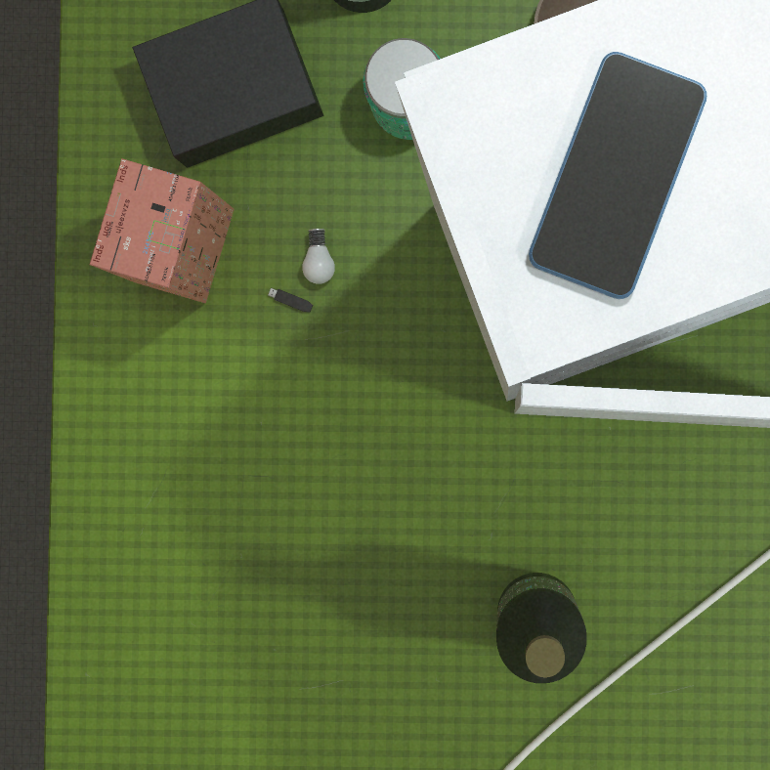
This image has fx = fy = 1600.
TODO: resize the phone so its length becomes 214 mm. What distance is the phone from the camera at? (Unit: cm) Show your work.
True size ≈ 14.3 cm
Edges: (576, 284), (659, 66)
Size in the image = √((659 − 576)² + (284 − 66)²) = 233 px
Depth = focal length × true size ÷ size in the image = 1600 × 14.3 ÷ 233 = 98.2 cm
